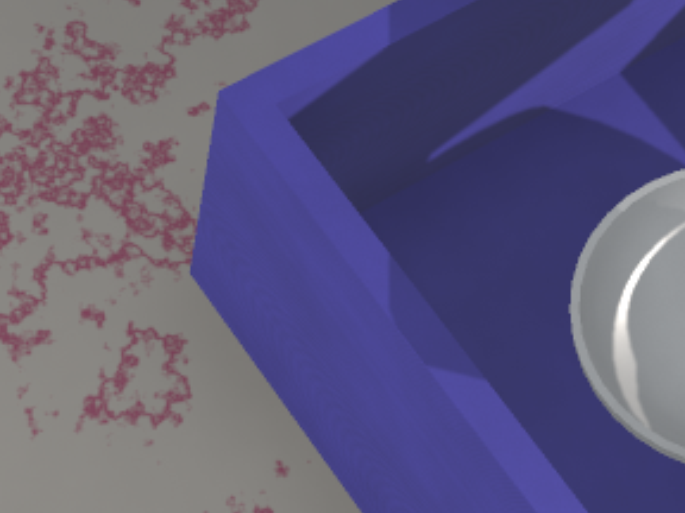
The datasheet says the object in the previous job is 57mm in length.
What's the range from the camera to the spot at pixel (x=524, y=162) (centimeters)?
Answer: 74 centimeters
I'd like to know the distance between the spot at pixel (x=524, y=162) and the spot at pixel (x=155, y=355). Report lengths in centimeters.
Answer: 16.6 centimeters
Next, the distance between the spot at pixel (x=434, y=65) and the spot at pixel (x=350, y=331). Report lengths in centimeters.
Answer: 10.7 centimeters
